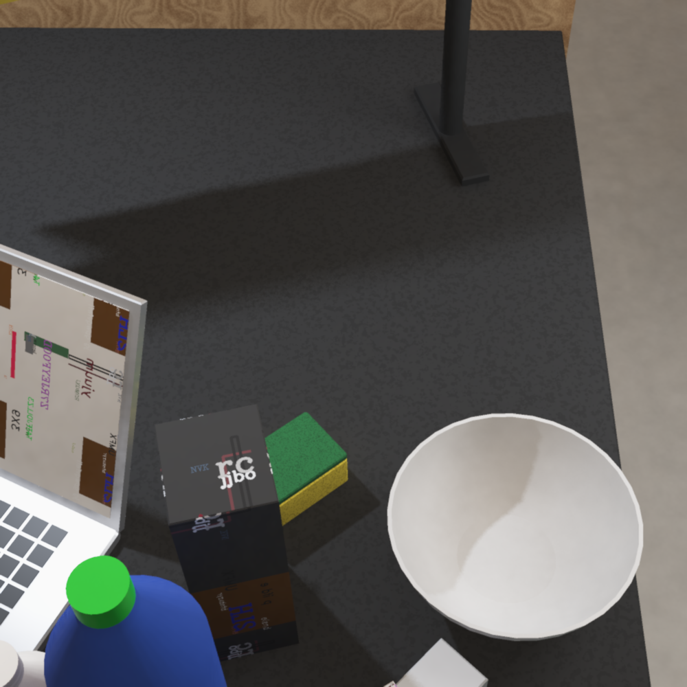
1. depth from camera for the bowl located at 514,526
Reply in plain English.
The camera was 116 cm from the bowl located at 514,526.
I'll go with the given 116 cm.
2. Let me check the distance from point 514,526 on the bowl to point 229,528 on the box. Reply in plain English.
40 cm
